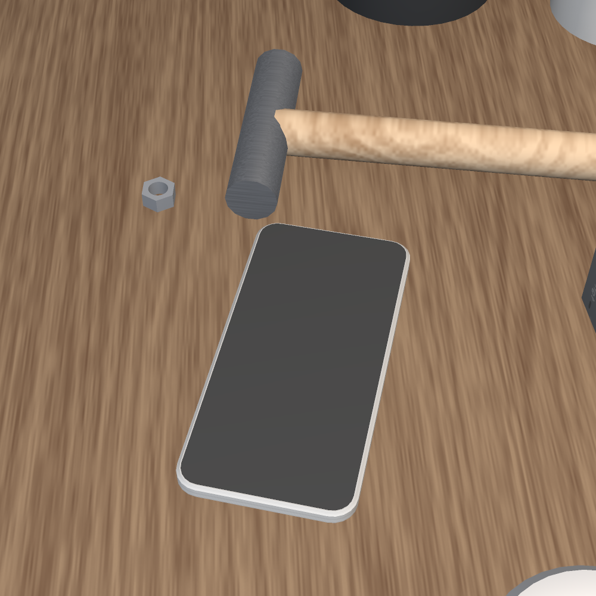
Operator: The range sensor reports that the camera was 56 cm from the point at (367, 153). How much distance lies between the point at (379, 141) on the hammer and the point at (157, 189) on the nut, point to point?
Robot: In the real scene, the point at (379, 141) on the hammer and the point at (157, 189) on the nut are separated by 11.1 cm, point to point.
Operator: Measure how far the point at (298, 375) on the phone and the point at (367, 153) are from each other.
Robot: The 3D distance between the point at (298, 375) on the phone and the point at (367, 153) comes to 13.8 cm.
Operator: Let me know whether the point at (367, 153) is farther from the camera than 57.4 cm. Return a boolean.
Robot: False
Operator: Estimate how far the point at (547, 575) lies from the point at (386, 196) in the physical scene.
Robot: Between the point at (386, 196) and the point at (547, 575), the distance is 22.7 cm.
